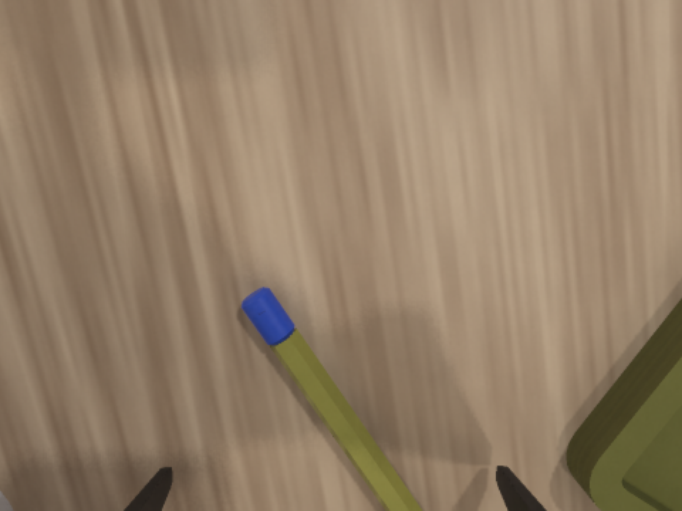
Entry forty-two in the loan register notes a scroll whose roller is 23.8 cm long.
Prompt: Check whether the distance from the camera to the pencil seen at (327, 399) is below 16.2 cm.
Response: yep

